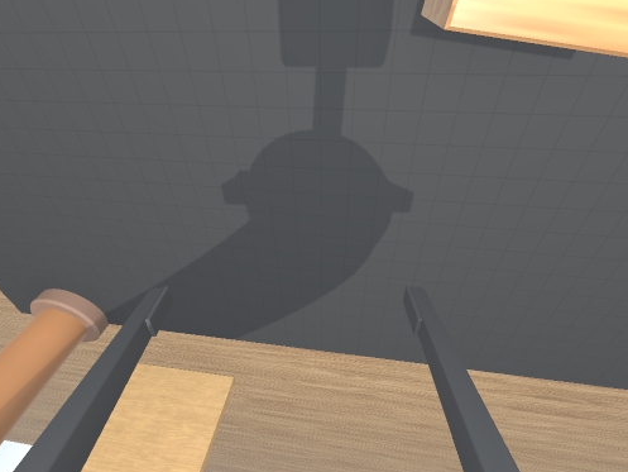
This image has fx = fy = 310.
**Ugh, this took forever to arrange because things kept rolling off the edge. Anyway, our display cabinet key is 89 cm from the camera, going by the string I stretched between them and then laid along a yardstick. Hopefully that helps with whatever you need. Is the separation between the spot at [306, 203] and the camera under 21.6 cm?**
no

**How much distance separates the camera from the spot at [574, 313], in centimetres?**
approximately 29.2 cm

